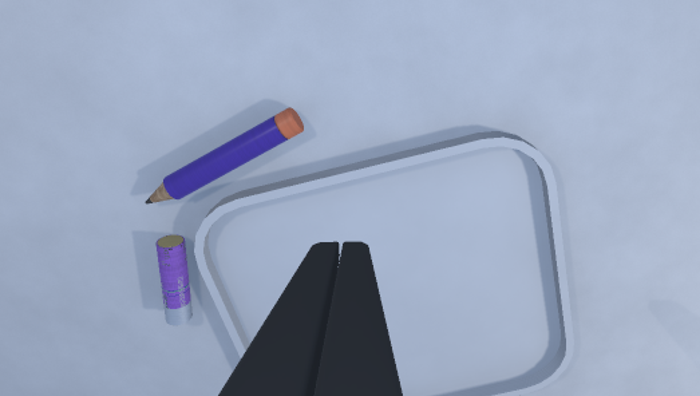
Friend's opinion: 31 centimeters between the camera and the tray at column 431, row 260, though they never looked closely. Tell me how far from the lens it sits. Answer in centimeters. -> Roughly 34.7 centimeters
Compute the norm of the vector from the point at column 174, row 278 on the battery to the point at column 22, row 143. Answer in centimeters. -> Roughly 13 centimeters
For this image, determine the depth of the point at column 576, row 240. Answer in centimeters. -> Roughly 34.1 centimeters
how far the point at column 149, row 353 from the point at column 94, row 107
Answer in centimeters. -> Roughly 19.9 centimeters
